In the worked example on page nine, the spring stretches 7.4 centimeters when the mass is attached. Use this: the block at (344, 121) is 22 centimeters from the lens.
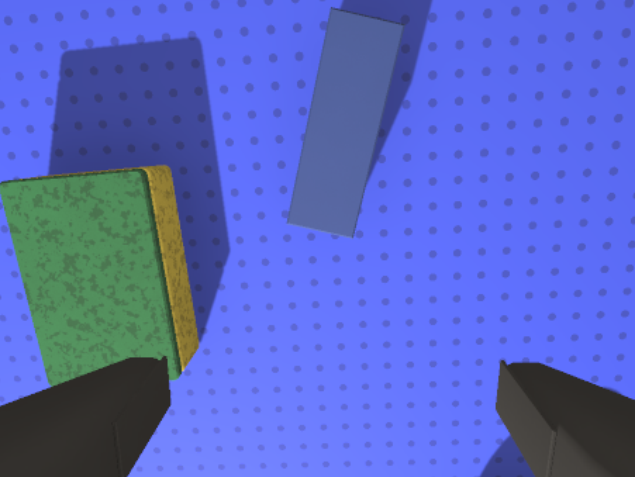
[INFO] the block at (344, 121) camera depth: 22 centimeters
